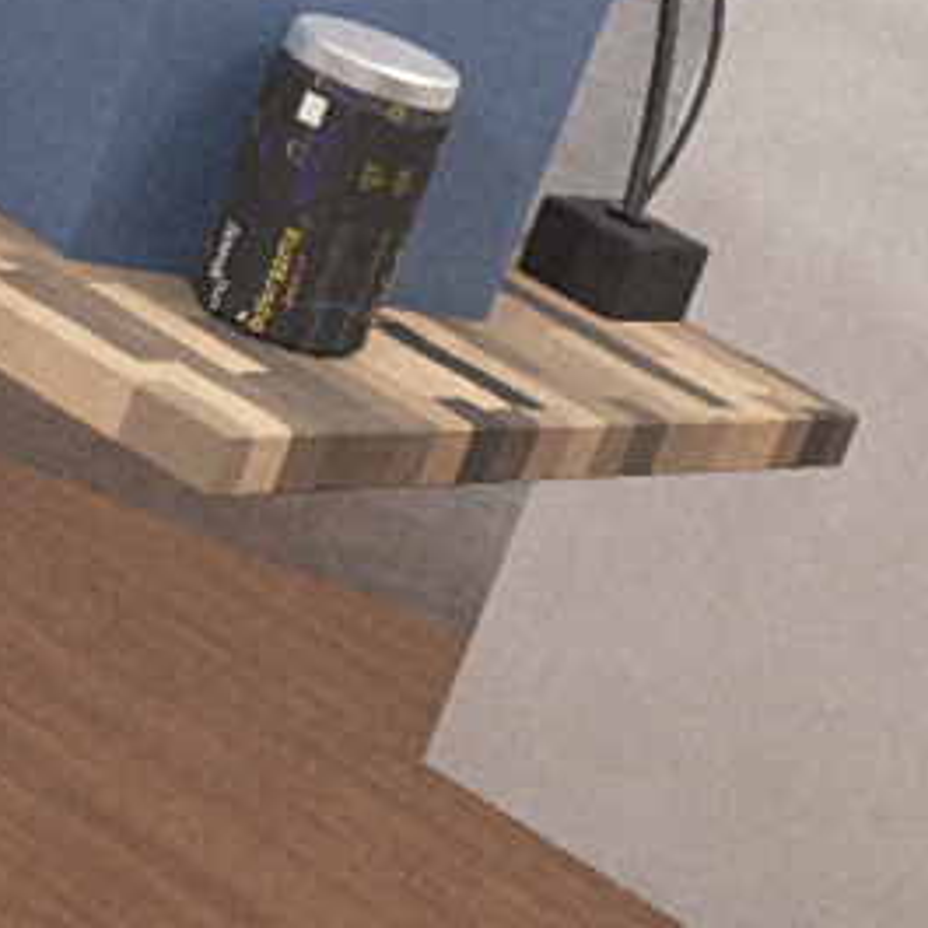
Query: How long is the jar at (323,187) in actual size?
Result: Approx. 0.5 feet.
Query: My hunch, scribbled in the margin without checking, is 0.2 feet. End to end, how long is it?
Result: Approx. 0.5 feet.
